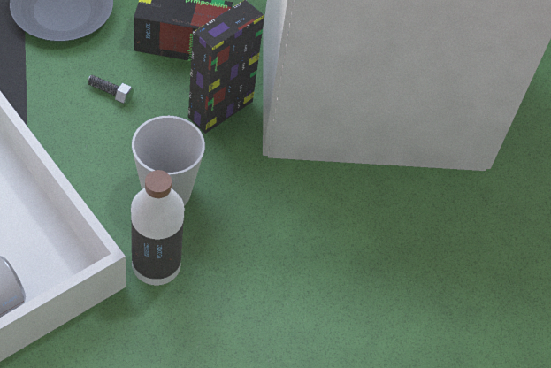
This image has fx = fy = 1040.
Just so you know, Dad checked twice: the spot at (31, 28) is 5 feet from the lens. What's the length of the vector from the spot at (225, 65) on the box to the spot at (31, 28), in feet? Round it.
1
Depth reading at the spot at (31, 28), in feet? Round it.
5
